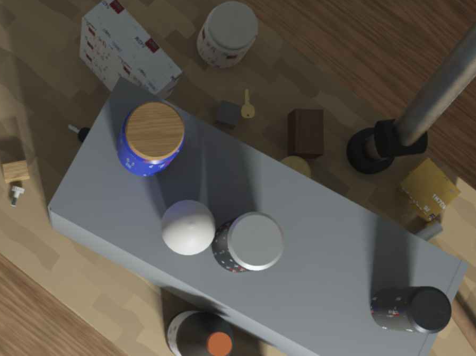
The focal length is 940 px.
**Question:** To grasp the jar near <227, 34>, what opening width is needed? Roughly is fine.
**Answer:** 8 centimeters

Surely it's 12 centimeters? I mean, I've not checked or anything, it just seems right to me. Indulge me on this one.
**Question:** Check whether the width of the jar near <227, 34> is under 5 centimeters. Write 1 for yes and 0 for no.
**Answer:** 0

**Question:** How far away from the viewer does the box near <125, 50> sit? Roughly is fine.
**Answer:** 132 centimeters

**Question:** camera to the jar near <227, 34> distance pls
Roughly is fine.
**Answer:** 145 centimeters

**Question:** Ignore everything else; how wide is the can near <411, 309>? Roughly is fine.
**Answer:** 5 centimeters

